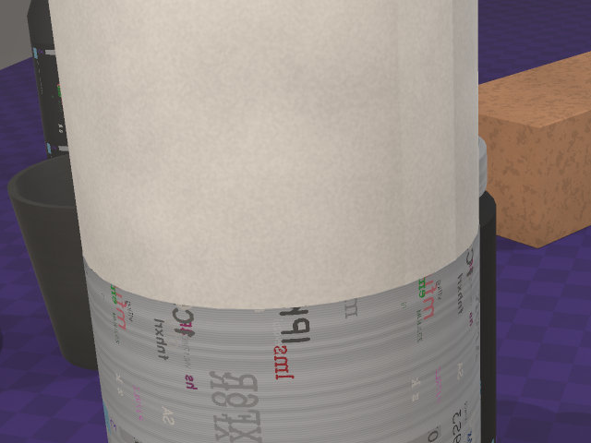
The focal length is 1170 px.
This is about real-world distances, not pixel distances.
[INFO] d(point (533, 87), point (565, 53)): 15.4 in.
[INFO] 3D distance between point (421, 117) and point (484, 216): 4.6 in.
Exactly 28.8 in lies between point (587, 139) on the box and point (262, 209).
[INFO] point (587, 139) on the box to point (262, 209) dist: 28.8 in.
